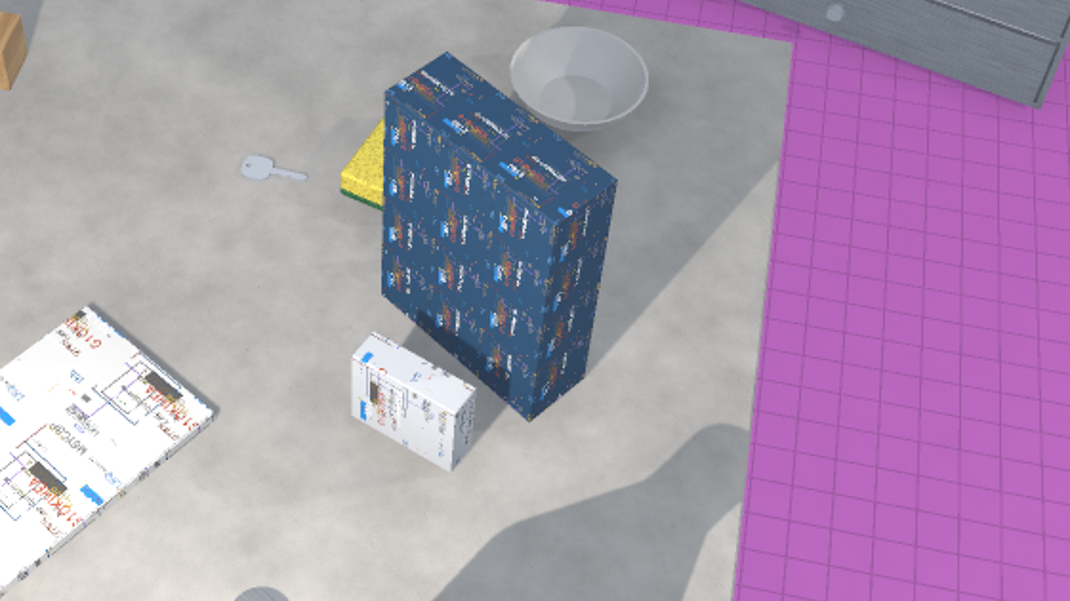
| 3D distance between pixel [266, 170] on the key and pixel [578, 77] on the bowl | 29 centimeters |
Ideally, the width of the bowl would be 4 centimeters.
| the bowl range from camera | 150 centimeters |
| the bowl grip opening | 11 centimeters |
